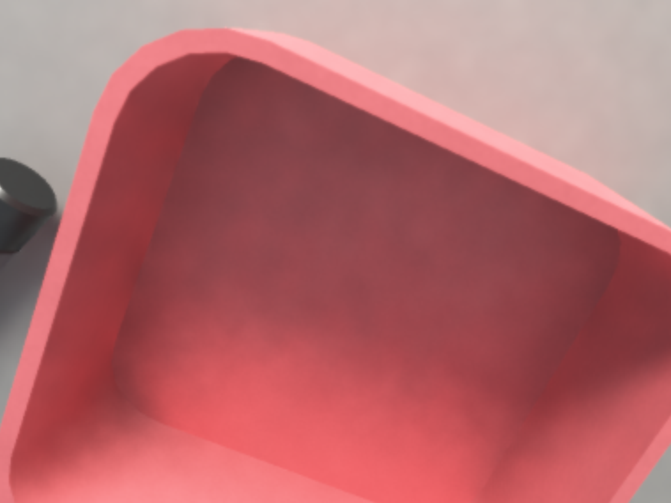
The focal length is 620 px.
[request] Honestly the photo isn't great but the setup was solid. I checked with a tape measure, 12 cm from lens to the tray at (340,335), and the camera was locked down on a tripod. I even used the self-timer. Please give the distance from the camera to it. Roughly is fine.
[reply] Along the camera's viewing axis, the tray at (340,335) is 12 cm out.
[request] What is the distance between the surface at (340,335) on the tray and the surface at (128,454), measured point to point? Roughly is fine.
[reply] The 3D distance between the surface at (340,335) on the tray and the surface at (128,454) comes to 4 cm.
